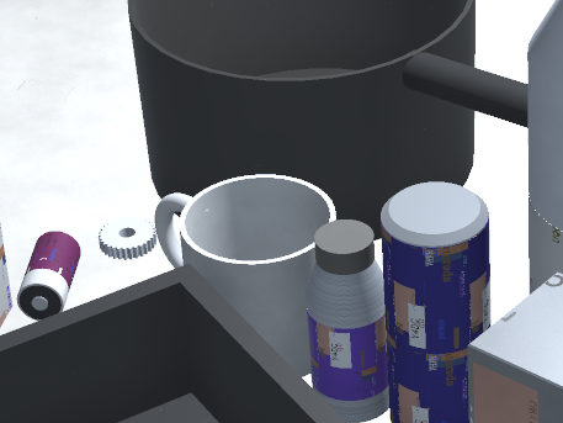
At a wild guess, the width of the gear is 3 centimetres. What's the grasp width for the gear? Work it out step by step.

Depth ≈ 146.0 cm
Endpoints: (100, 243), (156, 232)
Apparent size = √((156 − 100)² + (243 − 232)²) = 57 px
Focal length ≈ 2560 px
True size = depth × apparent size ÷ focal length = 146.0 × 57 ÷ 2560 = 3.3 cm
